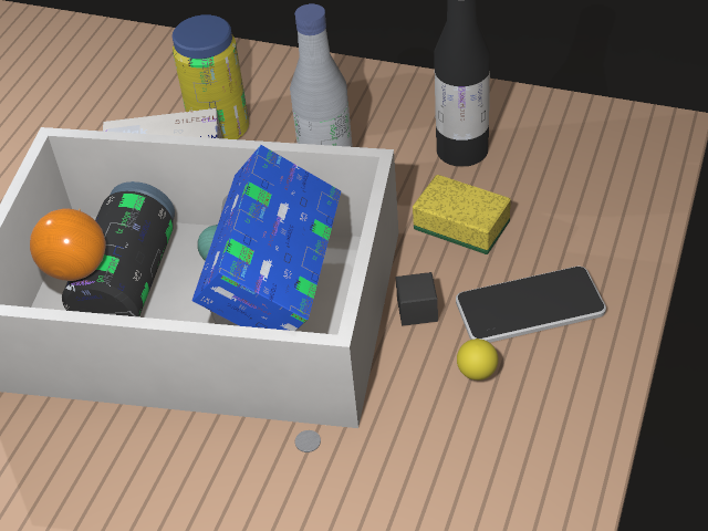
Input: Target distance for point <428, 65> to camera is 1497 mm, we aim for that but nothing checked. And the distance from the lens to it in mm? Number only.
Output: 2712
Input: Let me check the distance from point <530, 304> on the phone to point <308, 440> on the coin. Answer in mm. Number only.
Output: 268
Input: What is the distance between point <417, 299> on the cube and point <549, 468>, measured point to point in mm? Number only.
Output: 214
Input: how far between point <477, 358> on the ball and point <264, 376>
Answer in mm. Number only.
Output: 201
